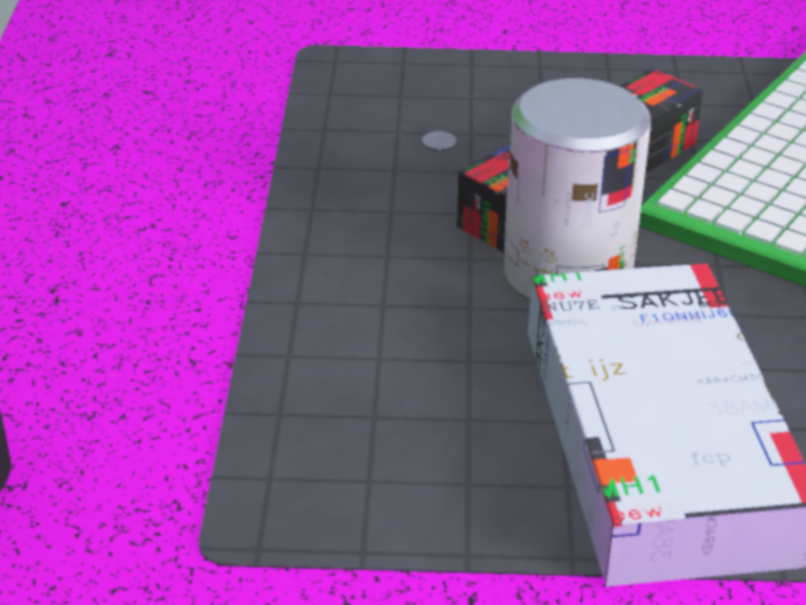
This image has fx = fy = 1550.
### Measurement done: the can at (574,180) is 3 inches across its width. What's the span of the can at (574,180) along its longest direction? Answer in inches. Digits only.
4

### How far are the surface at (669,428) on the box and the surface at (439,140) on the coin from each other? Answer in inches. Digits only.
14

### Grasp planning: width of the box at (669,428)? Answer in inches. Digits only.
4

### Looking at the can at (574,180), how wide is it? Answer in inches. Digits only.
3

